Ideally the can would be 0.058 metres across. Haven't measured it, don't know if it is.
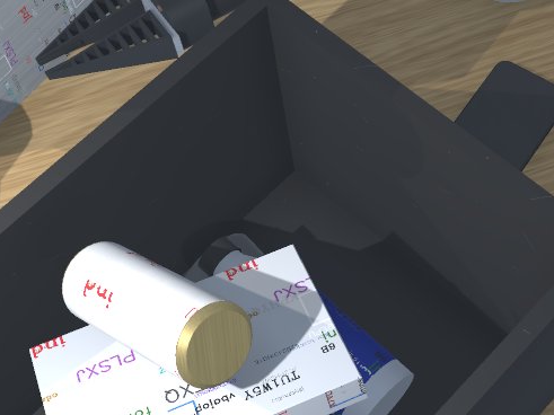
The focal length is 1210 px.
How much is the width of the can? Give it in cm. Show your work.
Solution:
Distance ≈ 70.7 cm
Opposite edges: (134, 350), (178, 275)
Size in pixels = √((178 - 134)² + (350 - 275)²) = 87 px
Actual size = distance · size in pixels / focal length = 70.7 · 87 / 1210 = 5.1 cm
